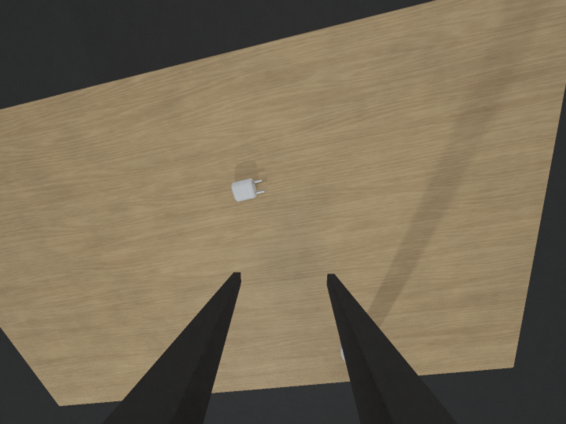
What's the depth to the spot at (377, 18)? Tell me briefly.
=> Roughly 29.6cm from the viewpoint.
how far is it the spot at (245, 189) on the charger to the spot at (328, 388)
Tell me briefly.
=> It's about 185.9cm.
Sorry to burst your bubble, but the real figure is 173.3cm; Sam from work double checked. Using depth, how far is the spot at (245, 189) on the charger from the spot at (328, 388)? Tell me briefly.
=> It's 173.3cm.
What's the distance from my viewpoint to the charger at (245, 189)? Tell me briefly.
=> 32.9cm.
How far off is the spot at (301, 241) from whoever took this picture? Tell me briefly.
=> It's 37.9cm away.
